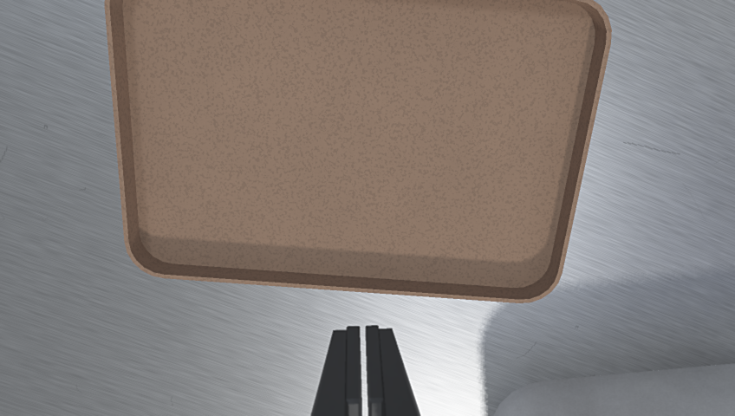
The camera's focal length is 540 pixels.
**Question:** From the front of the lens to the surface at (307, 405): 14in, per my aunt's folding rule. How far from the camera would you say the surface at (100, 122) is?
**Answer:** About 11.6in

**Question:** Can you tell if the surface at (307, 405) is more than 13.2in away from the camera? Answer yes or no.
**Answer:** Yes

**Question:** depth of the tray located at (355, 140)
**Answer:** About 11.5in

